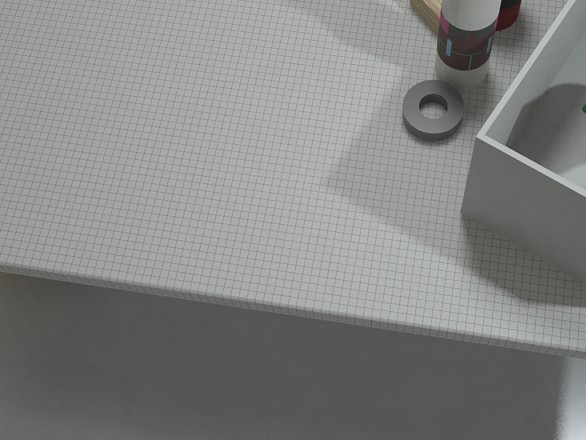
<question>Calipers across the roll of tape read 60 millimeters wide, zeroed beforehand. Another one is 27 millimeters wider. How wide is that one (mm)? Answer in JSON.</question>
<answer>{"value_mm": 87}</answer>
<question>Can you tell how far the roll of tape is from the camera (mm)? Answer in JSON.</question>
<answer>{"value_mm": 911}</answer>
